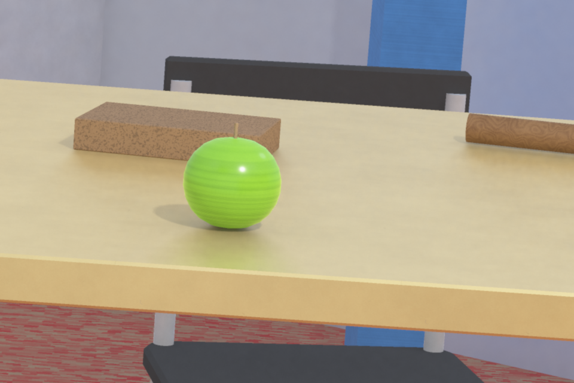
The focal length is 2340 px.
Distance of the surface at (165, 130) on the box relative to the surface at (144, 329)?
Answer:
3.45 meters
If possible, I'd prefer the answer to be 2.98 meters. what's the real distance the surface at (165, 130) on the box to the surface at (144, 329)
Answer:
3.45 meters
